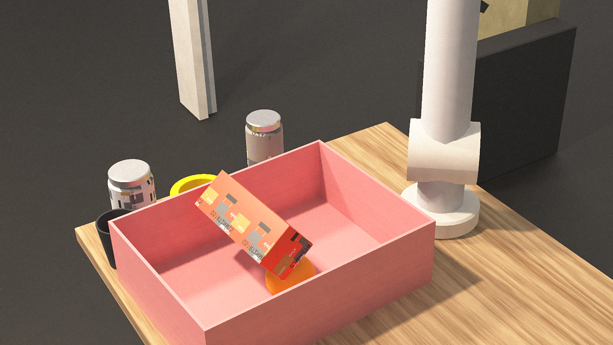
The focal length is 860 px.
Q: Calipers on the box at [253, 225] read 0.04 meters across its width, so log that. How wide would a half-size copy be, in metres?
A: 0.02 meters
